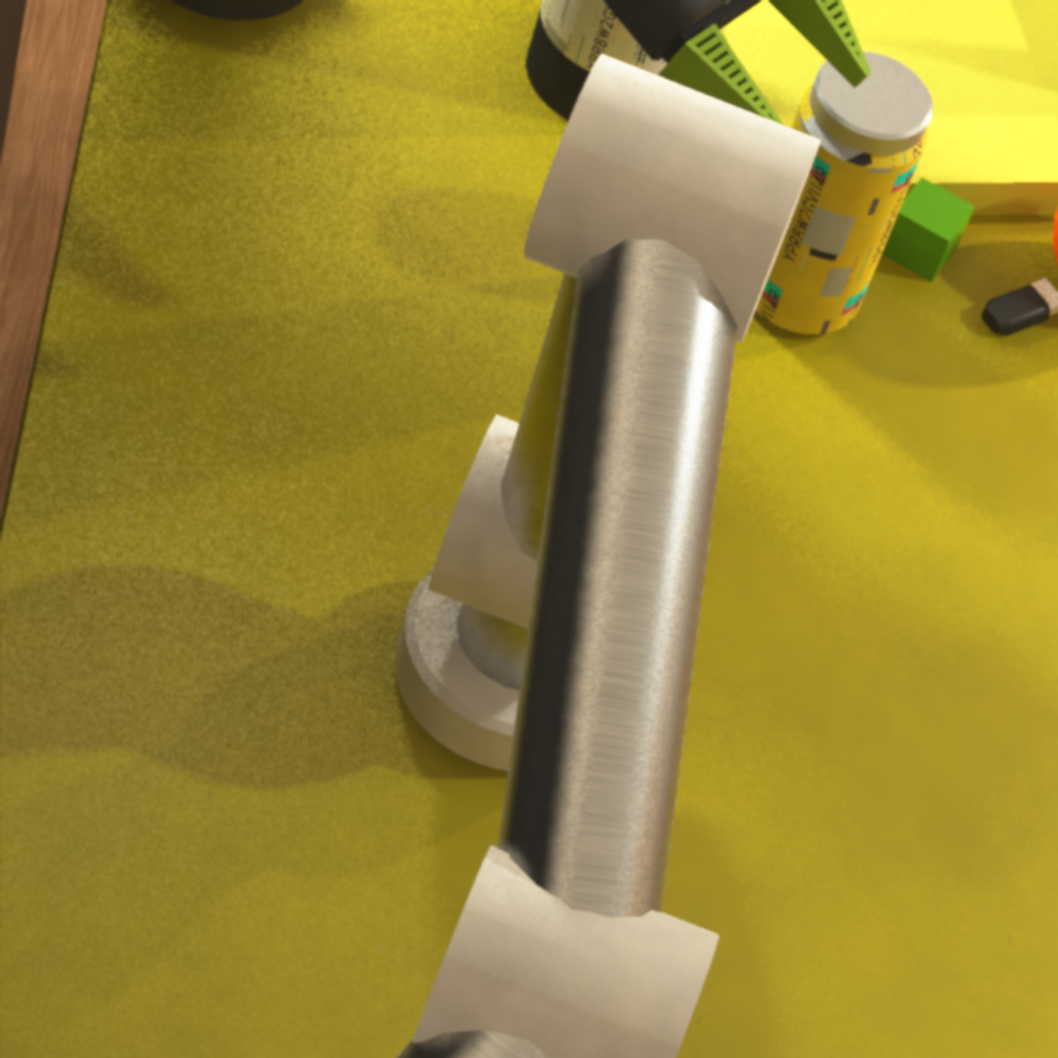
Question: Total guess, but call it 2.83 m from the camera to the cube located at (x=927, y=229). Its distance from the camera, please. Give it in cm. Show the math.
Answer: Physical size ≈ 3.5 cm
Endpoints: (899, 214), (956, 246)
Size in the image = √((956 − 899)² + (246 − 214)²) = 65 px
Focal length ≈ 3960 px
Depth = focal length × physical size ÷ size in the image = 3960 × 3.5 ÷ 65 = 213.2 cm
